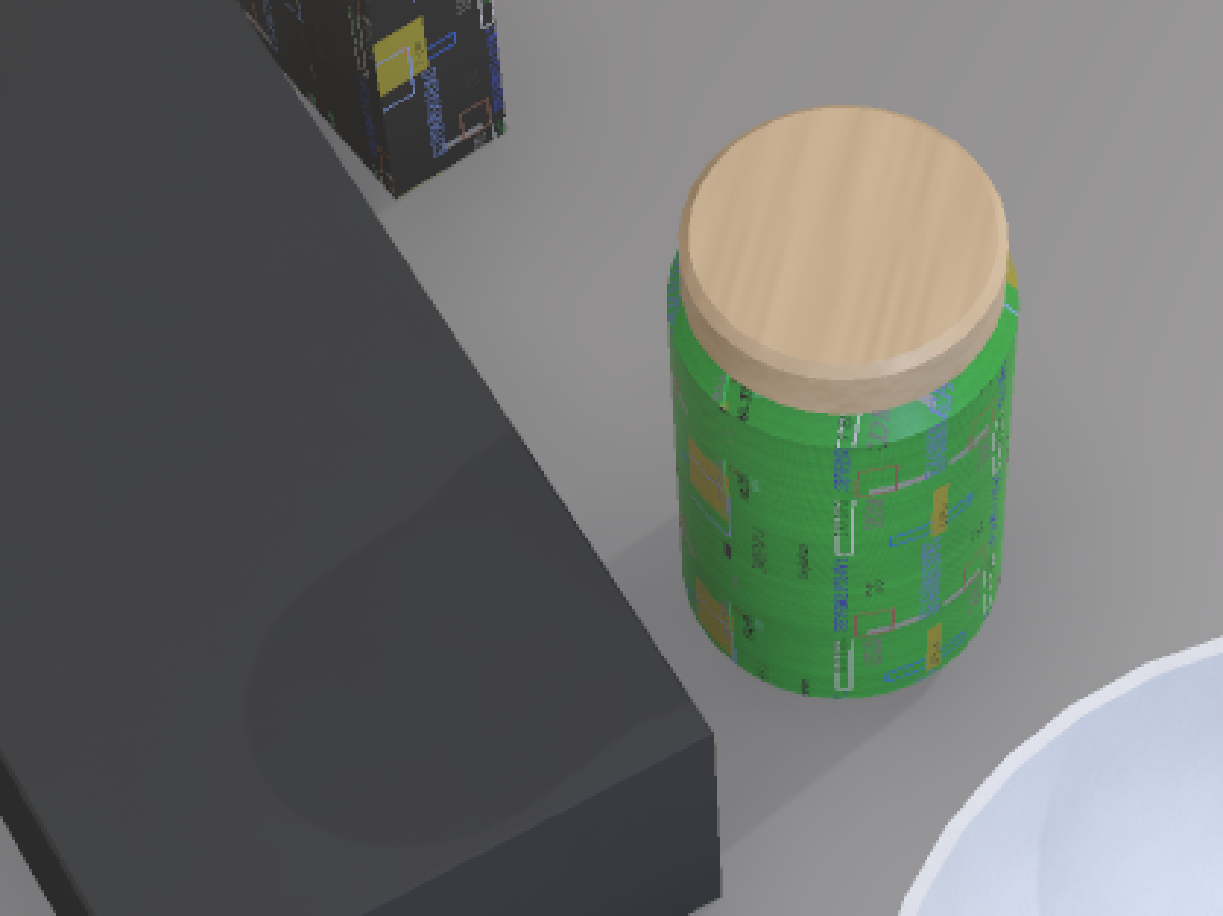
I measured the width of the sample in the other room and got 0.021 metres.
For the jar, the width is 0.061 metres.
